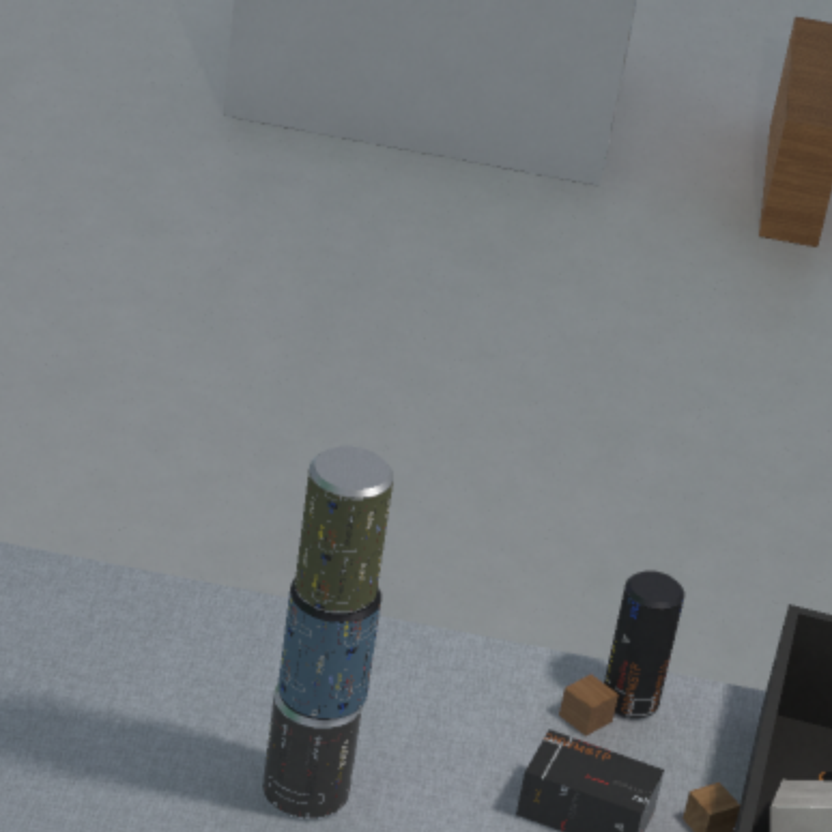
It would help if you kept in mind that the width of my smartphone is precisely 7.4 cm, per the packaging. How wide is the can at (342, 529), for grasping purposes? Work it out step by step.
Depth ≈ 212.0 cm
Edges: (302, 524), (383, 535)
Apparent span = √((383 − 302)² + (535 − 524)²) = 82 px
Focal length ≈ 2720 px
Physical span = depth × apparent span / focal length = 212.0 × 82 / 2720 = 6.4 cm
